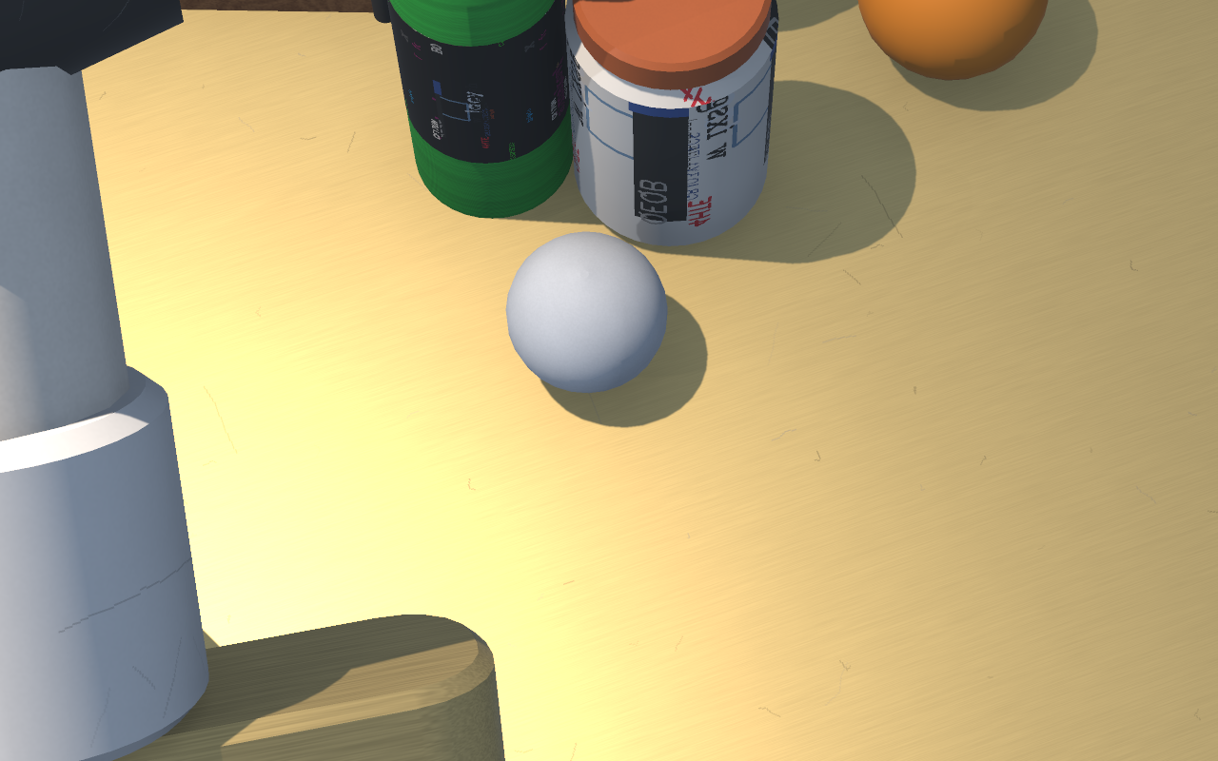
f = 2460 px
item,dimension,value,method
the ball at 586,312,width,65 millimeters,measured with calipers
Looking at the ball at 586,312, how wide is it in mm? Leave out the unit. 65
